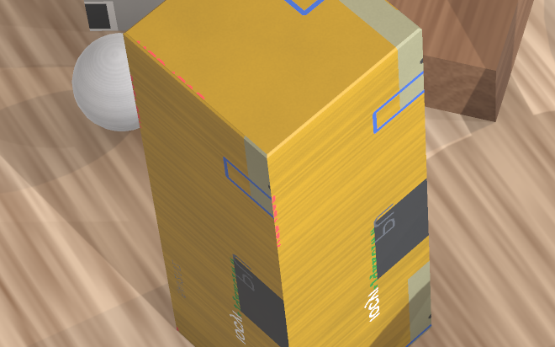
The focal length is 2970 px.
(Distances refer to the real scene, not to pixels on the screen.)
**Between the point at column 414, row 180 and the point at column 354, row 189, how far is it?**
0.039 metres.

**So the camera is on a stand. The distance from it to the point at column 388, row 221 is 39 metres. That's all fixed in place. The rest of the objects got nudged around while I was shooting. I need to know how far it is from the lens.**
That 39 metres doesn't fit this picture. I'd estimate 1.067 metres.

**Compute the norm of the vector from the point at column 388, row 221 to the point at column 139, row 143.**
0.18 metres.

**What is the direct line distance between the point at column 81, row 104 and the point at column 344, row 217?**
0.196 metres.

